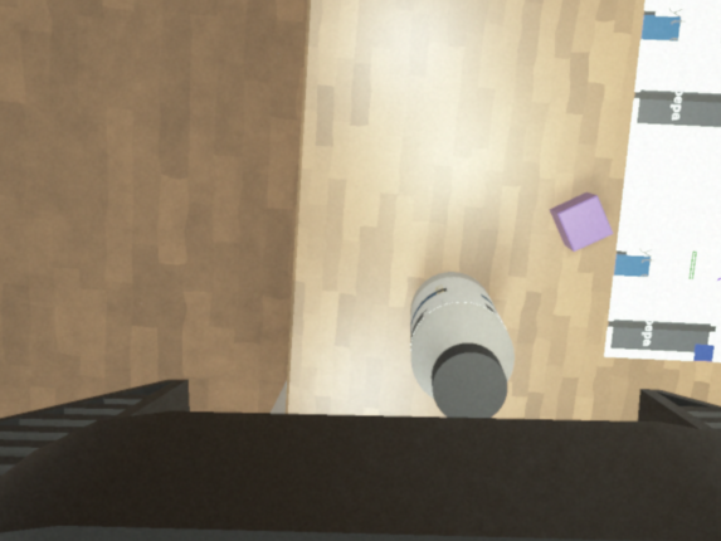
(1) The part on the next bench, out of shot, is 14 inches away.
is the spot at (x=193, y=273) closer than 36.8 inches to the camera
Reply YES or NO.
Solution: NO
